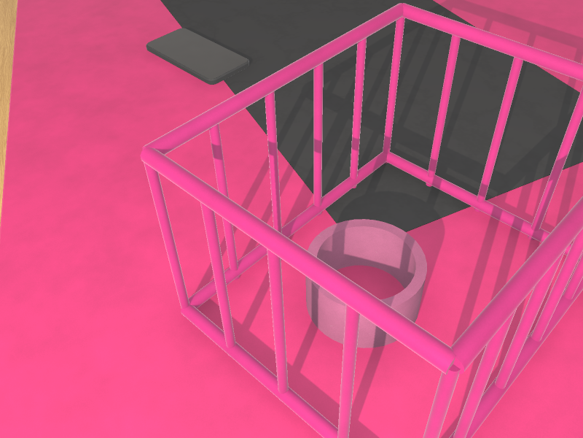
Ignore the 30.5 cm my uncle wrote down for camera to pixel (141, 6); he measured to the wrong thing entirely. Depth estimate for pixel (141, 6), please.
The depth of pixel (141, 6) is 89.8 cm.

